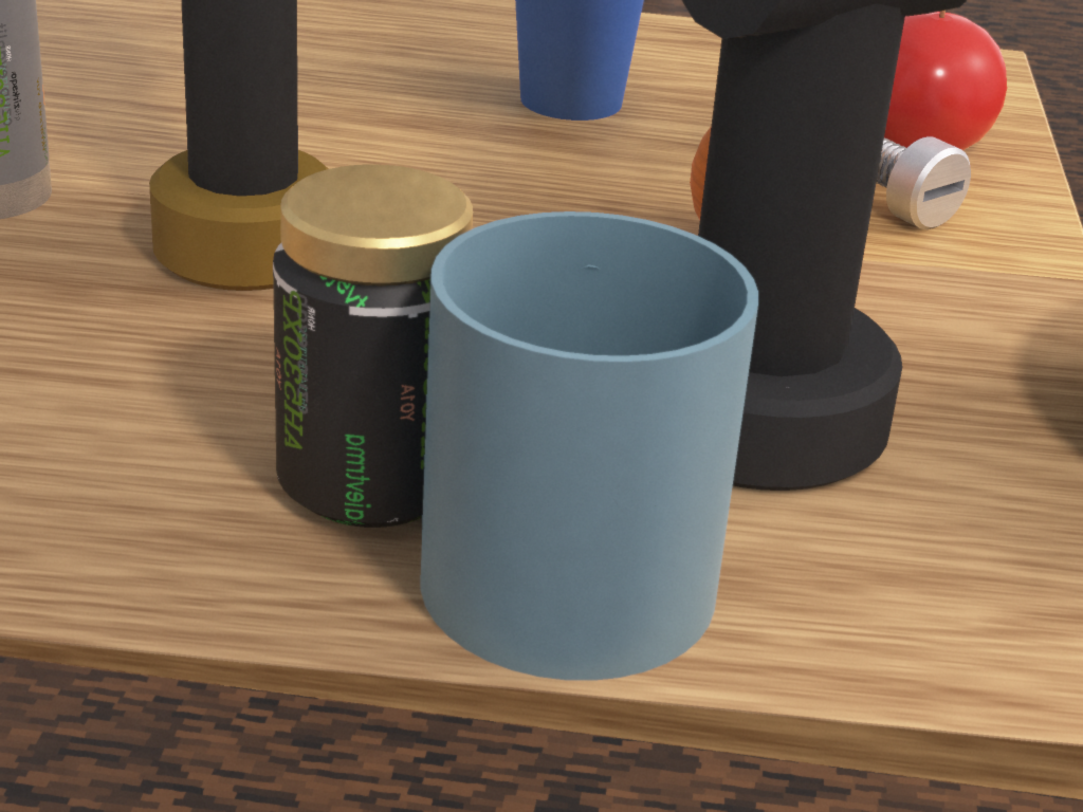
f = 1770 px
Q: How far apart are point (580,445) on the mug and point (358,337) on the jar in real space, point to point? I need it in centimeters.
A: roughly 9 cm
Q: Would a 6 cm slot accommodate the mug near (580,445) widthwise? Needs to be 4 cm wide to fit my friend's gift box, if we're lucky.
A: no
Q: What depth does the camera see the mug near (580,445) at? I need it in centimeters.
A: roughly 46 cm
